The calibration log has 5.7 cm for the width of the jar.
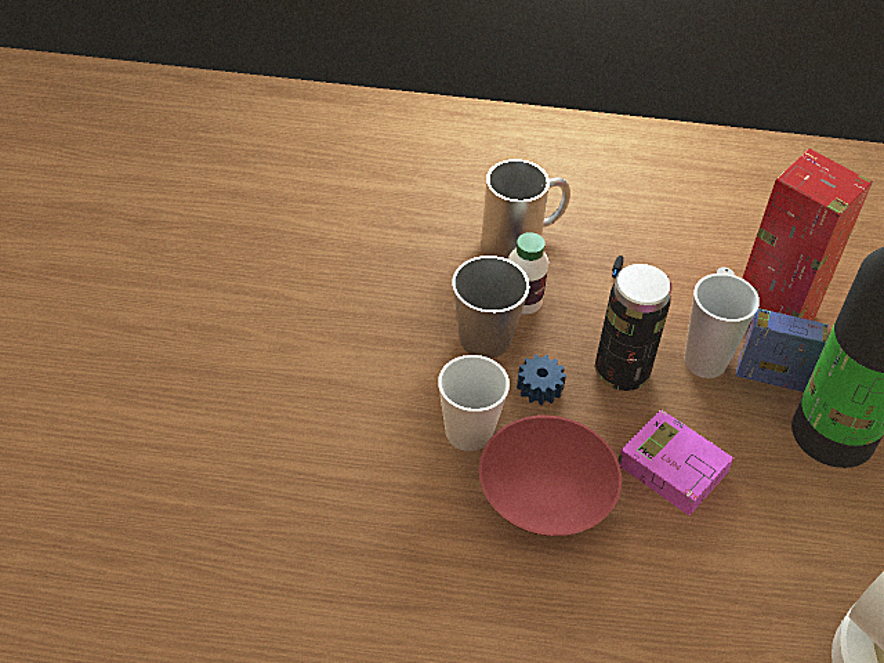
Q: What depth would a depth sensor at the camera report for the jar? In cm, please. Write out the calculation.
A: Actual span ≈ 5.7 cm (as stated)
Endpoints: (606, 320), (661, 334)
Span in pixels = √((661 - 606)² + (334 - 320)²) = 57 px
Focal length ≈ 1180 px
Distance = focal length × actual span / span in pixels = 1180 × 5.7 / 57 = 118.0 cm
